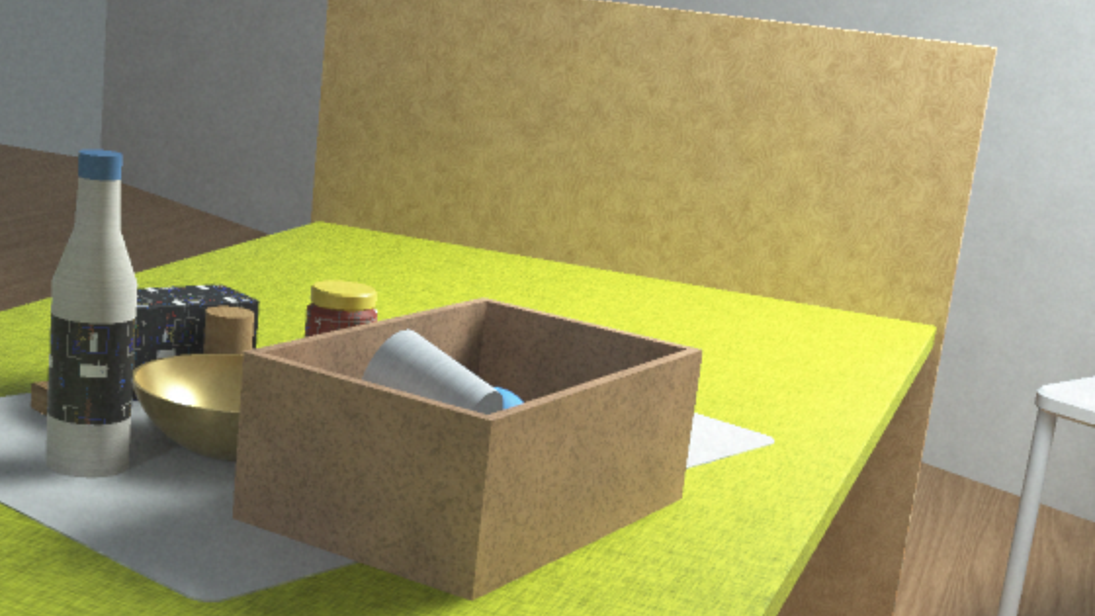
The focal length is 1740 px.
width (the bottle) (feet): 0.2
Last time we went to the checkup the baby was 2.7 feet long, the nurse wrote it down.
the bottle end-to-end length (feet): 0.8
